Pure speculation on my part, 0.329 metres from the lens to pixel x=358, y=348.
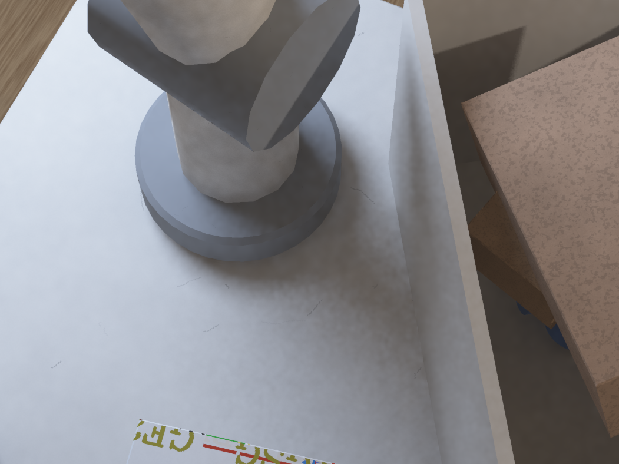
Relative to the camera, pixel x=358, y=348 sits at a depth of 0.976 metres.
